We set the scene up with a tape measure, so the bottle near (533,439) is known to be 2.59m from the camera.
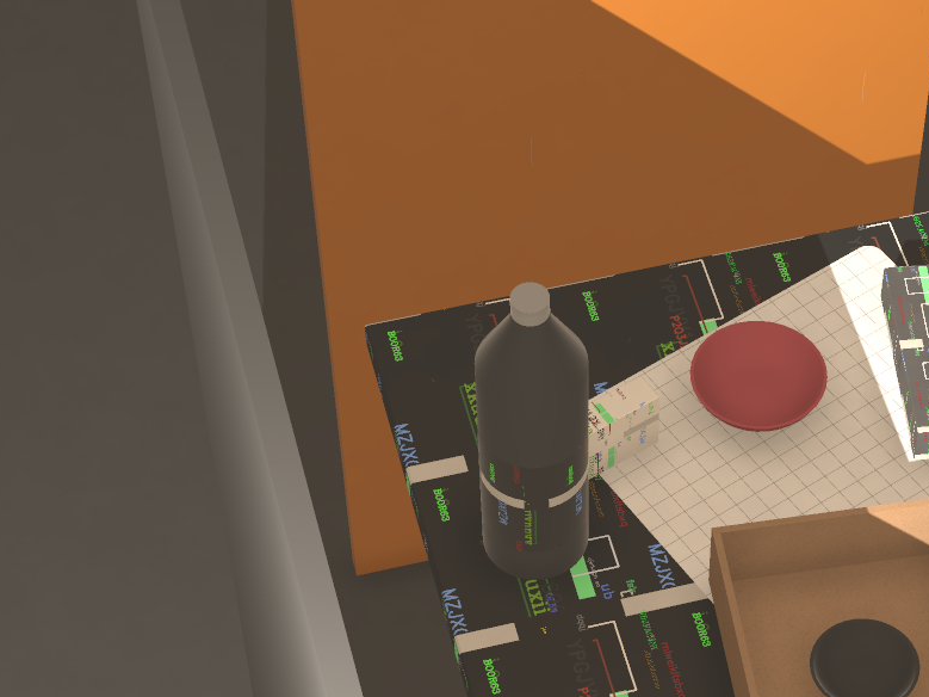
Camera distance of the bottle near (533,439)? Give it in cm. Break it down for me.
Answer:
Depth ≈ 259.0 cm, as given
So the depth is 259.0 cm.
